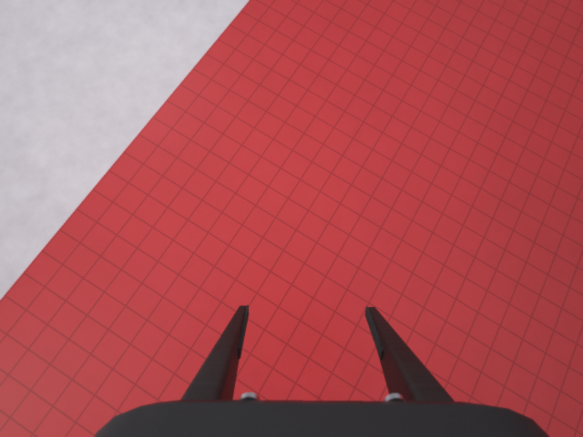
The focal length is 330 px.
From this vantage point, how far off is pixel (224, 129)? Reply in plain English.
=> Maybe 29 cm.
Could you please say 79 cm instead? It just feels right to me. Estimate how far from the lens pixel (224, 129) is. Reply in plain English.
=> Depth: 29 cm.
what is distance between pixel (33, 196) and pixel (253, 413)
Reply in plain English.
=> Just about 109 cm.
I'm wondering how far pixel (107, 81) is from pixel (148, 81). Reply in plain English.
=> Straight line: 12 cm.
